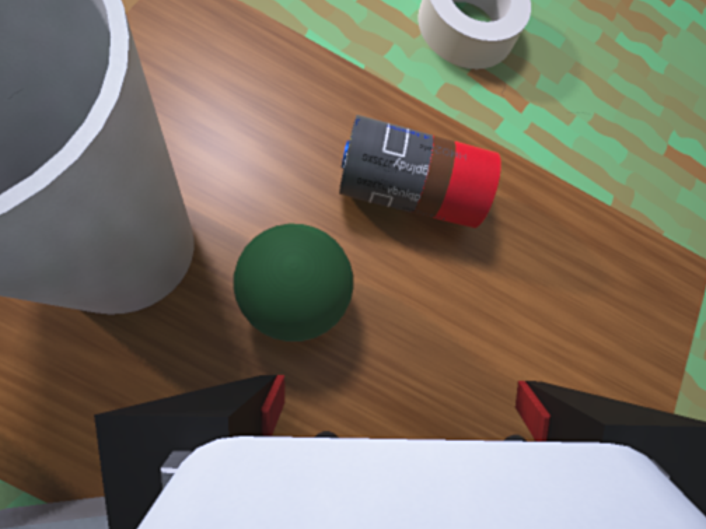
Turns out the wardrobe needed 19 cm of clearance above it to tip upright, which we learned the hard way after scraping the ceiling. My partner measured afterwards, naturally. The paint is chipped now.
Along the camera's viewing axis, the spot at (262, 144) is 20 cm out.
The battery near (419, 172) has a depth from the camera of 17 cm.
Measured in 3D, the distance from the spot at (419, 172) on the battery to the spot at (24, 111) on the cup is 13 cm.
